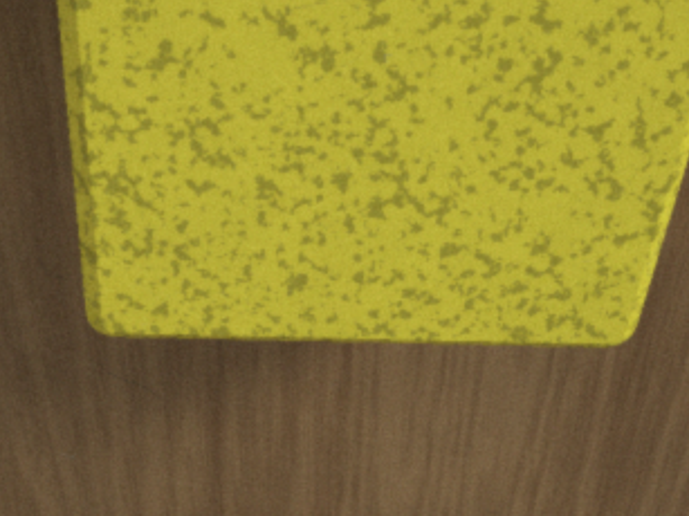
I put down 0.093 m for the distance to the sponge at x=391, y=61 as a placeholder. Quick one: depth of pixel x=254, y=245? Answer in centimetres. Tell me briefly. Estimated at 10.7 centimetres.
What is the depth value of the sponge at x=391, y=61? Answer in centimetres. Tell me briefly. Close to 9.8 centimetres.
